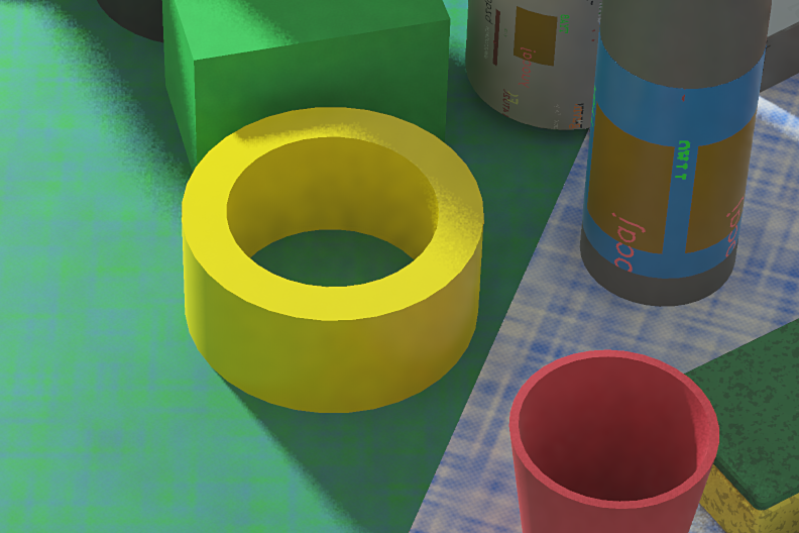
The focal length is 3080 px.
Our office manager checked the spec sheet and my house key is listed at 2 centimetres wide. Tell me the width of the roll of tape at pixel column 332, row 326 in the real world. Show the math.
Distance from the camera ≈ 108.9 cm
Opposite edges: (184, 259), (480, 259)
Span in the image = 480 − 184 = 296 px
True span = distance from the camera × span in the image / focal length = 108.9 × 296 / 3080 = 10.5 cm
